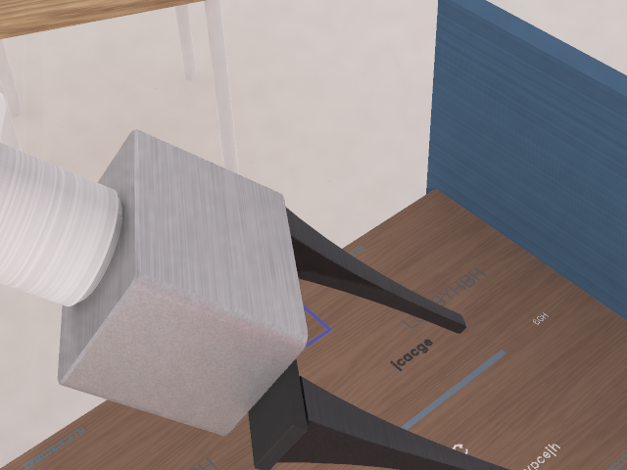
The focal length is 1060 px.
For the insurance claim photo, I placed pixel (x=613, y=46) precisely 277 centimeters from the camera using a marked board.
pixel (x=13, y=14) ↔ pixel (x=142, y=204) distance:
170 centimeters
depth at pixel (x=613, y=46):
277 centimeters
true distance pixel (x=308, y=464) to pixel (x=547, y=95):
38 centimeters
